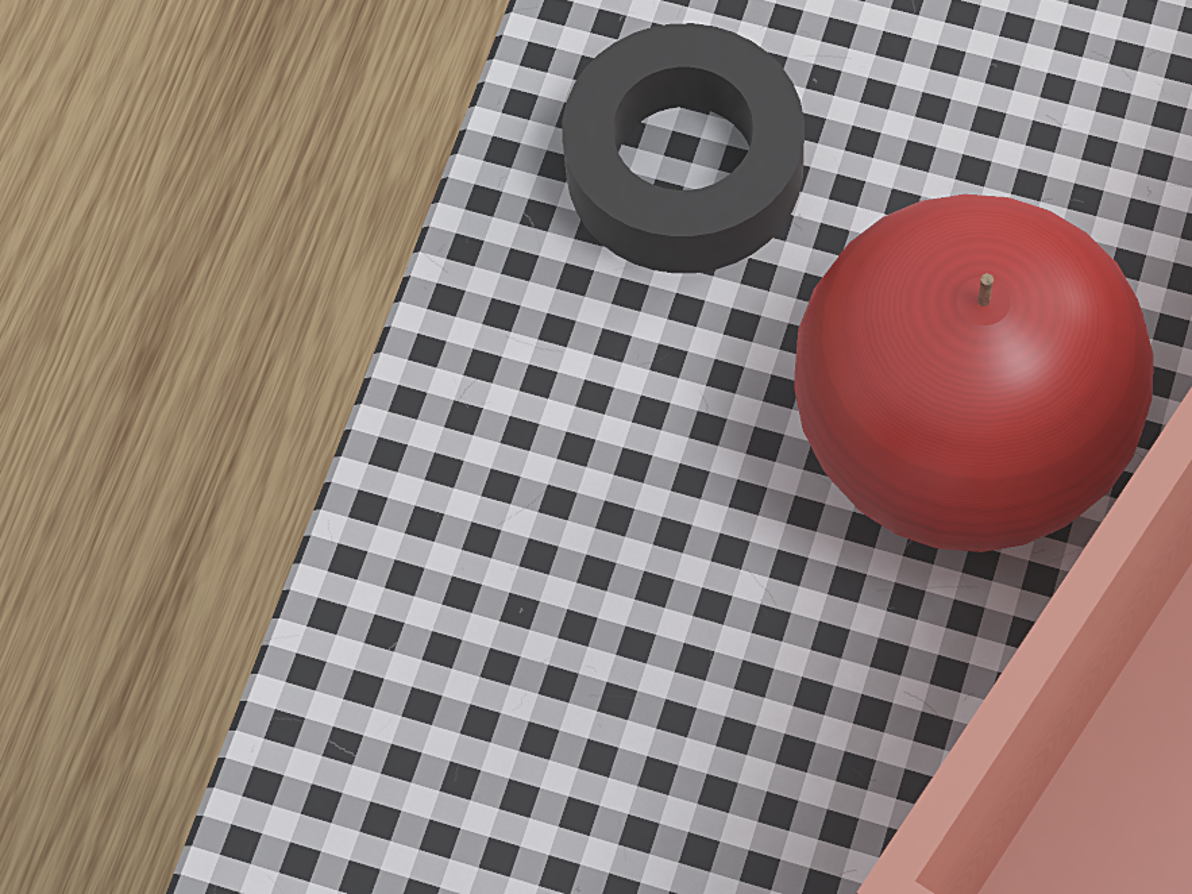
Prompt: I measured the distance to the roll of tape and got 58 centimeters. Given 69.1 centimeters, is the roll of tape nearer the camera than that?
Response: Yes.

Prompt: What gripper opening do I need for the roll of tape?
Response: 4.3 centimeters.

